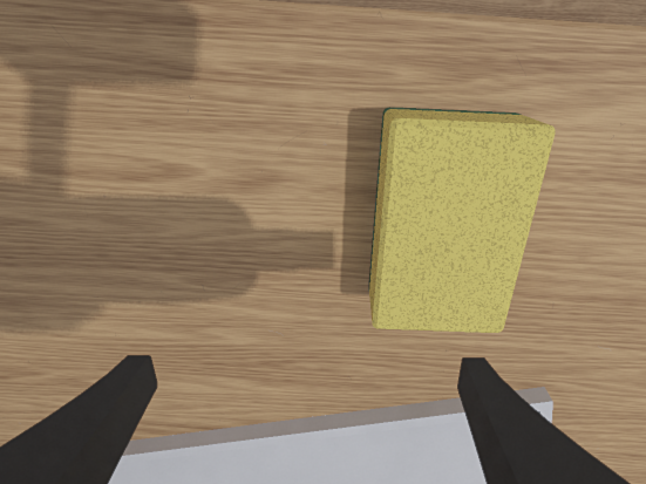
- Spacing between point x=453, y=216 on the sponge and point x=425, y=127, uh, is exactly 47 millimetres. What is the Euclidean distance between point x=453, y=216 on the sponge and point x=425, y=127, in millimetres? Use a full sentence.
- Measured point to point, point x=453, y=216 on the sponge and point x=425, y=127 are 47 millimetres apart.
